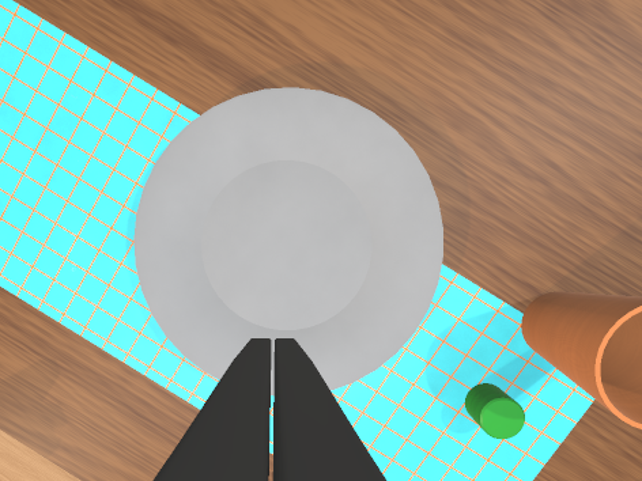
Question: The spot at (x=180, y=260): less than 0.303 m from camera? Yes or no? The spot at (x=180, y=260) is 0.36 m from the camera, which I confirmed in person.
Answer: No

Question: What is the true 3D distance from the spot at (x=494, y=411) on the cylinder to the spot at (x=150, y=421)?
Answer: 0.373 m

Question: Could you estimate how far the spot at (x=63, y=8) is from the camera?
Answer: 0.353 m.

